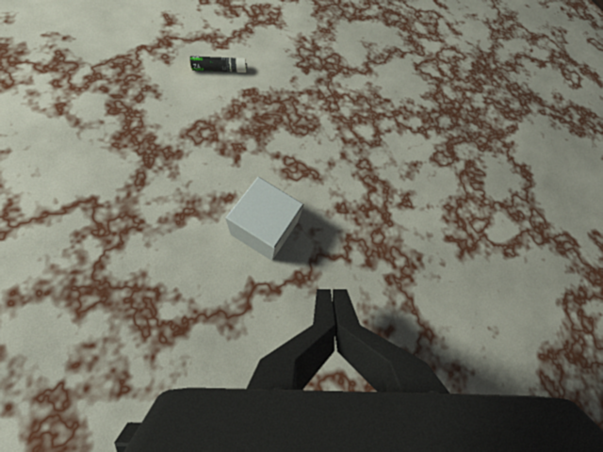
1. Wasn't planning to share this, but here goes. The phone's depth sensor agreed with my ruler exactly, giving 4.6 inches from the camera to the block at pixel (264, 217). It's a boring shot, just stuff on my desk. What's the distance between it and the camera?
4.6 inches, as you mentioned.
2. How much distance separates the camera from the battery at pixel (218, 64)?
The camera is 6.5 inches from the battery at pixel (218, 64).
